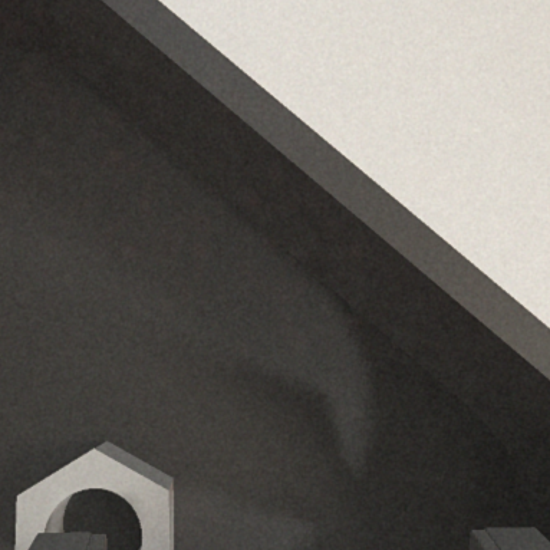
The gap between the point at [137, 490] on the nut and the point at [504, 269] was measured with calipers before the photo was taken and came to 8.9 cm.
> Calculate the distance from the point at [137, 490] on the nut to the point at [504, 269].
8.9 cm.
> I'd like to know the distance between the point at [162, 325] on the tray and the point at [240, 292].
1.7 cm.
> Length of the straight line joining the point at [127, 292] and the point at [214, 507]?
4.6 cm.
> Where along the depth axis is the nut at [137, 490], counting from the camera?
9.4 cm.
